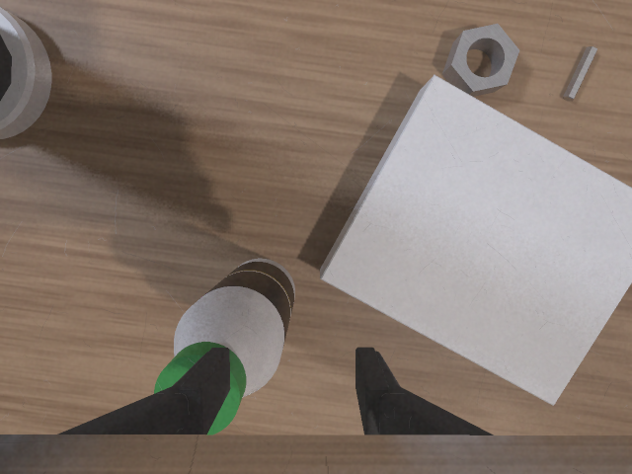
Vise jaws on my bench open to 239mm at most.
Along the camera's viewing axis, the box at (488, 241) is 257mm out.
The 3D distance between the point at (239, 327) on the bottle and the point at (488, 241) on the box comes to 168mm.
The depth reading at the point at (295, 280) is 299mm.
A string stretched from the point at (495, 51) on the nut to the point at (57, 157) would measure 310mm.
